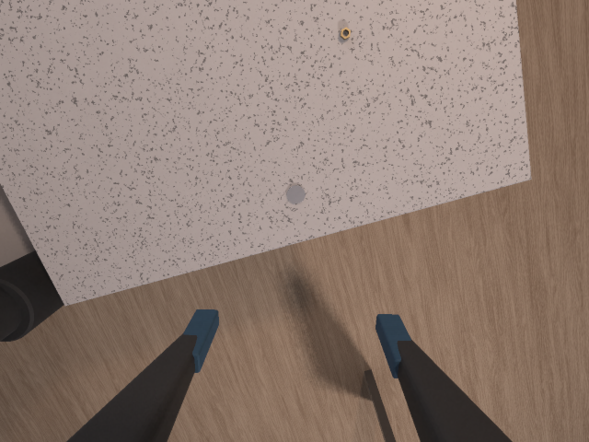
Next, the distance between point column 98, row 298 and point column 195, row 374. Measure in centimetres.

Approximately 56.2 cm

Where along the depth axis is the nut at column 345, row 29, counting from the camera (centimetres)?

Approximately 34.2 cm

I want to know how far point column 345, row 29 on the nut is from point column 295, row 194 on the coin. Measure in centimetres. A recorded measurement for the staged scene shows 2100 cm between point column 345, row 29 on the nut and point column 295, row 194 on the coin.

It looks closer to 18.1 cm, so I'd double-check that 2100 cm.

